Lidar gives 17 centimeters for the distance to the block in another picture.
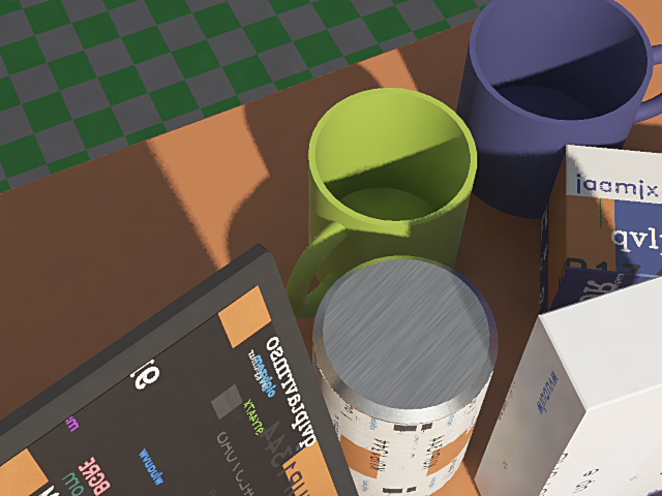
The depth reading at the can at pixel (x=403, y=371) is 43.7 centimeters.
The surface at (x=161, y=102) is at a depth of 168.4 centimeters.
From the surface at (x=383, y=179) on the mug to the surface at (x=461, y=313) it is 16.3 centimeters.
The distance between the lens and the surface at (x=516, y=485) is 46.3 centimeters.
